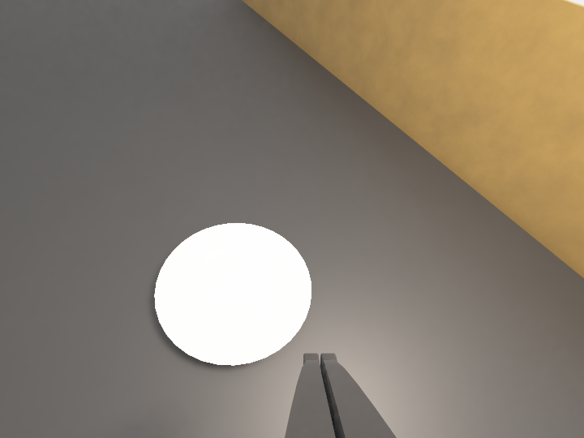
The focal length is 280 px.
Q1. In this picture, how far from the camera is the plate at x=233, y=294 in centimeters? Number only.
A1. 33.2

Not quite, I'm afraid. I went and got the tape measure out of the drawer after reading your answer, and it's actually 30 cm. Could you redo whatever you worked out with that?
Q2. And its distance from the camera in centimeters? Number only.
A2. 30

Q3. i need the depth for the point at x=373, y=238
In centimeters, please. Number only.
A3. 38.7

